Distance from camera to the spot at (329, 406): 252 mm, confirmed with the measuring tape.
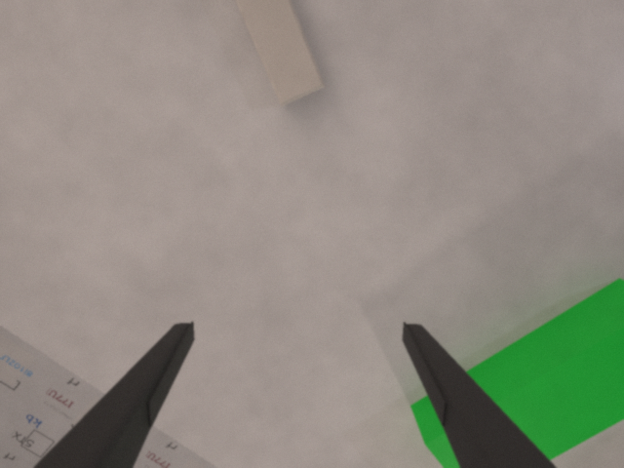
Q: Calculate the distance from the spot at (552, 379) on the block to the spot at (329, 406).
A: ~123 mm
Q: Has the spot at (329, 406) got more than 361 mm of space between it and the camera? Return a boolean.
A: False
